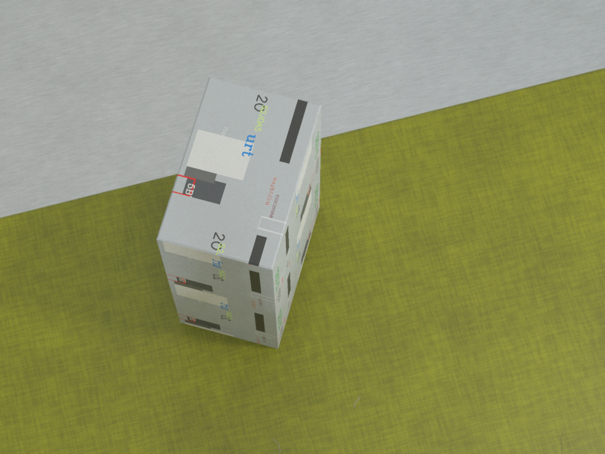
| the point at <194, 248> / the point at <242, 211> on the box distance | 1.2 inches. |
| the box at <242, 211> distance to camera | 31 inches. |
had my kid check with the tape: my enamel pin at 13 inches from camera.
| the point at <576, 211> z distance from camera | 37.5 inches. |
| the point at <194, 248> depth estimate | 30.8 inches. |
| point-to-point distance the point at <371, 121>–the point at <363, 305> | 42.4 inches. |
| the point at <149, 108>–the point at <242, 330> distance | 44.3 inches. |
